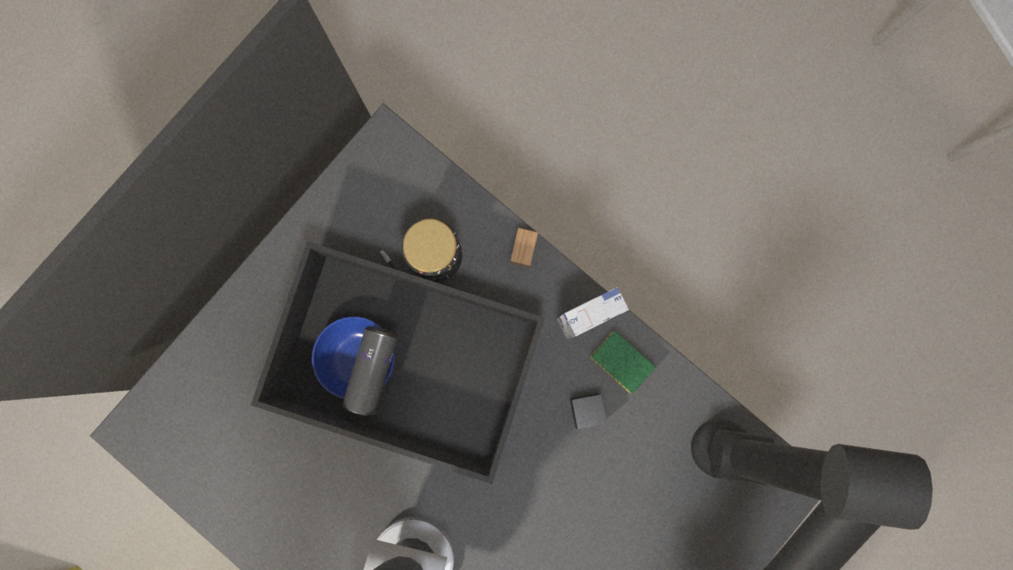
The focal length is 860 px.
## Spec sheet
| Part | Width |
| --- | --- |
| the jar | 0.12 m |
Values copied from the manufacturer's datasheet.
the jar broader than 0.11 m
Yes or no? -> yes
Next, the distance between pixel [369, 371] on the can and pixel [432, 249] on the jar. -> 0.26 m
